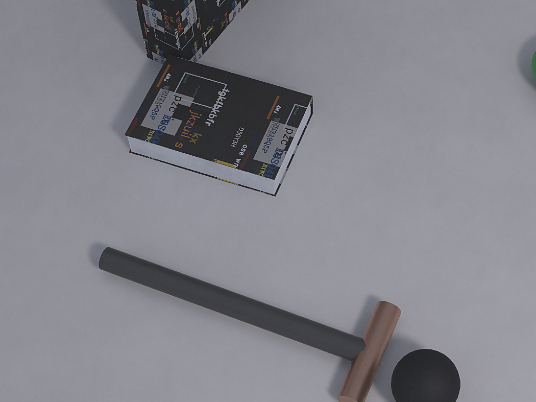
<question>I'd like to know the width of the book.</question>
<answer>12 cm.</answer>
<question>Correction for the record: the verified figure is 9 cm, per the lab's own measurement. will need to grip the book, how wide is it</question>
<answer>9 cm.</answer>
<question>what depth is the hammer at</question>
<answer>85 cm.</answer>
